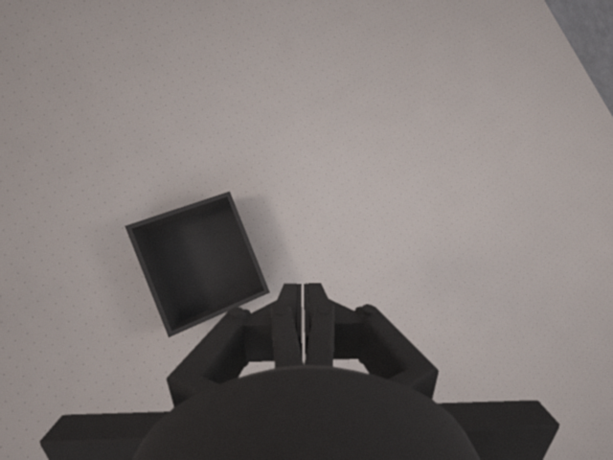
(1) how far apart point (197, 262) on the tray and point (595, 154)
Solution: 53.4cm
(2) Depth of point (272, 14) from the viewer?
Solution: 26.6cm.
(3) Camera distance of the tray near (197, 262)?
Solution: The tray near (197, 262) sits about 22.5cm away.
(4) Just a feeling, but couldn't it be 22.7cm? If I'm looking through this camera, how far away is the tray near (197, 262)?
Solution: 22.5cm or so.
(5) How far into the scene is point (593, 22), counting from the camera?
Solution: The depth is 153.6cm.
